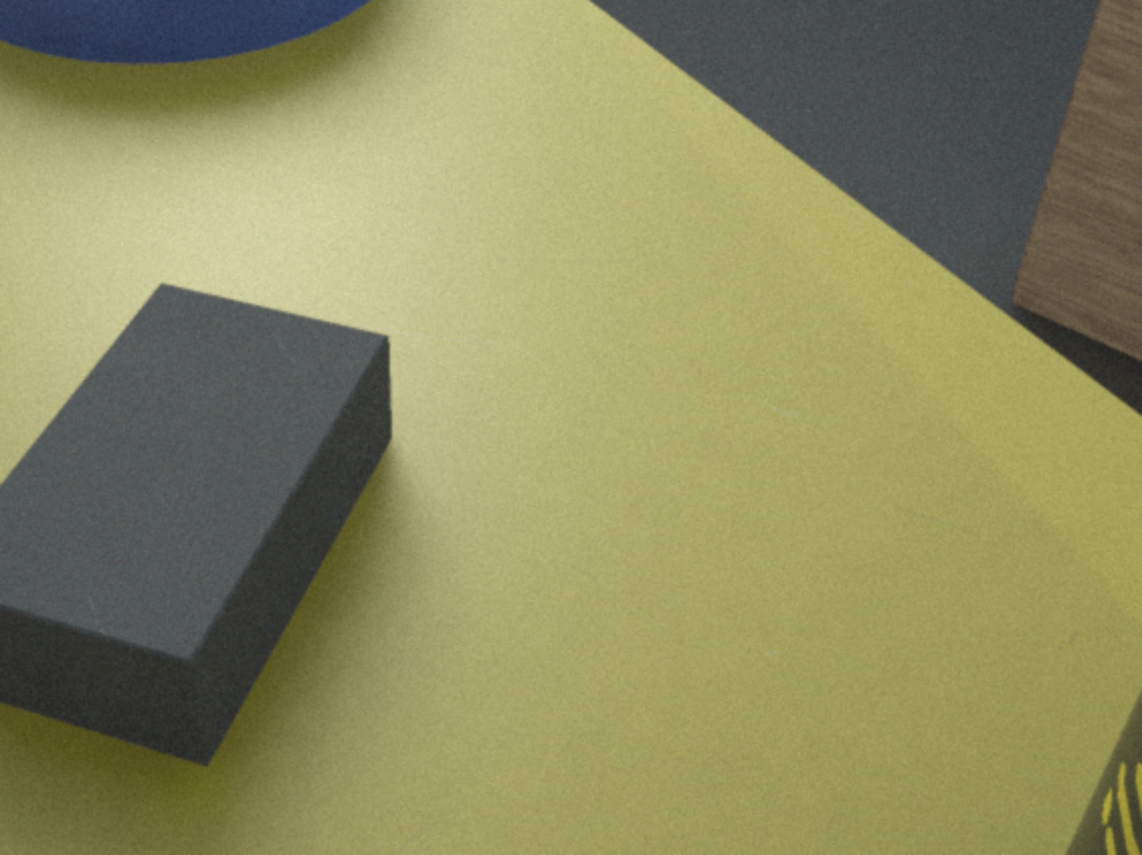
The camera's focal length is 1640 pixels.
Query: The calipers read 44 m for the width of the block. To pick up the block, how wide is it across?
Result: That 44 m doesn't fit this picture. I'd estimate 44 mm.
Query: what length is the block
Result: Approximately 72 mm.
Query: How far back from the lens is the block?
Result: It's 225 mm away.
